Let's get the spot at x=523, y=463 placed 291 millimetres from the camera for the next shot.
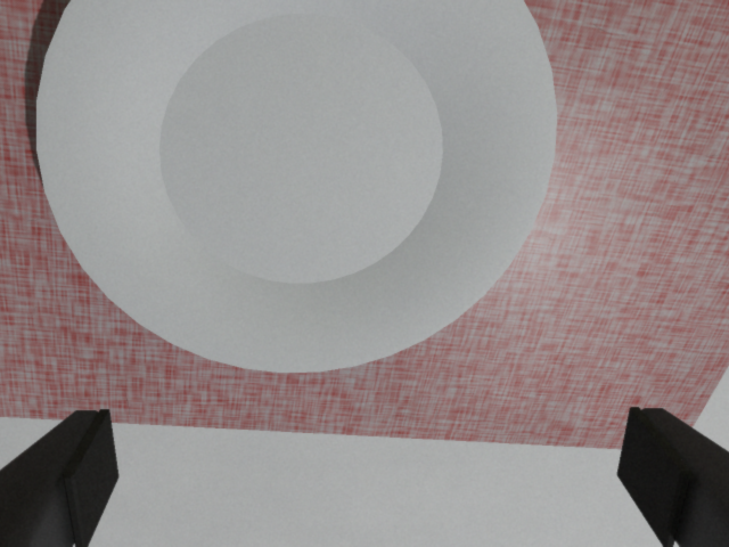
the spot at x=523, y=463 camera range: 397 millimetres
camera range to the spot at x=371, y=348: 318 millimetres
